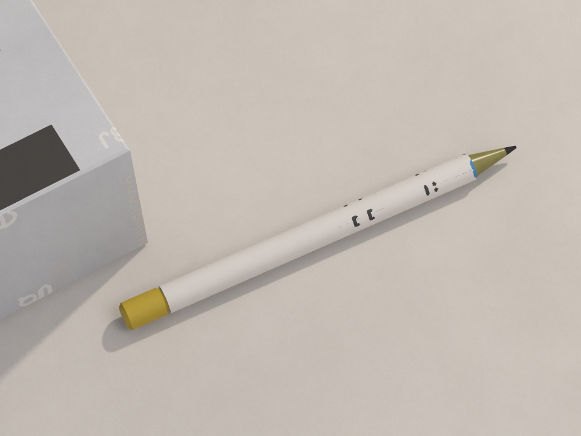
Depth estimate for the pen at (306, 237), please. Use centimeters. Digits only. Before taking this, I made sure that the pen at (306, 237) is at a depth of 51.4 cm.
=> 51.4
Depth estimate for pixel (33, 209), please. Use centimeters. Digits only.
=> 47.4
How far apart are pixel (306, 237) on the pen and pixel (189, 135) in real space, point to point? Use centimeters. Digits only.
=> 5.6
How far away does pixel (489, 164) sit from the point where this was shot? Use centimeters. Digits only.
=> 52.9
